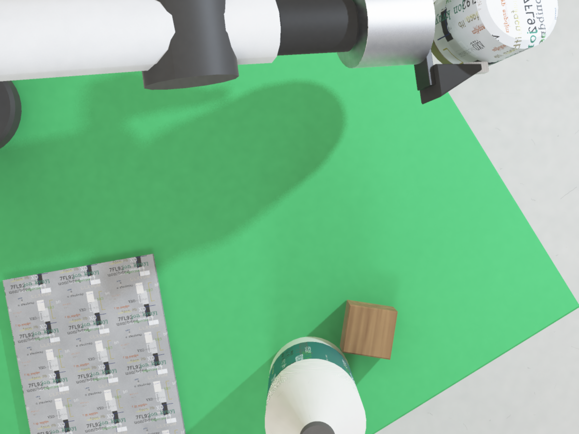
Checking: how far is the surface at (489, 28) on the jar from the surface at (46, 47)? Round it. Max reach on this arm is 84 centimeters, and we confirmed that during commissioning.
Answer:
About 36 centimeters
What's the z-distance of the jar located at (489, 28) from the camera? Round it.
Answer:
About 89 centimeters
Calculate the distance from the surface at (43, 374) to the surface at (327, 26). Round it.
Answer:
About 52 centimeters
